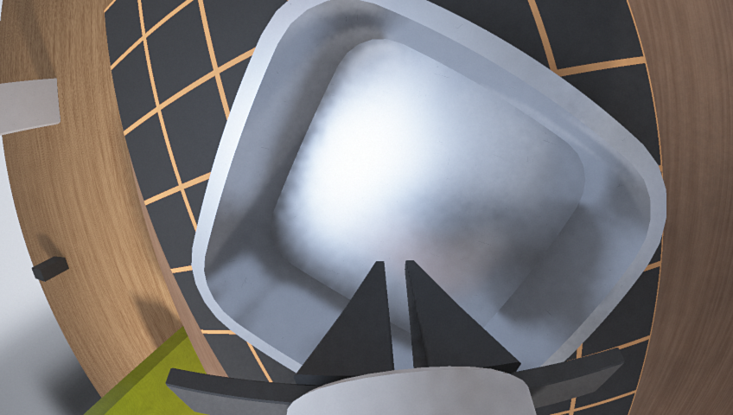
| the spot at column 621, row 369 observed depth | 15.6 cm |
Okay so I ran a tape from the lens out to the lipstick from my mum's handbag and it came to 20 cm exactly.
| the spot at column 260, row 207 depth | 15.5 cm |
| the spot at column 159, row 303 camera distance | 162.9 cm |
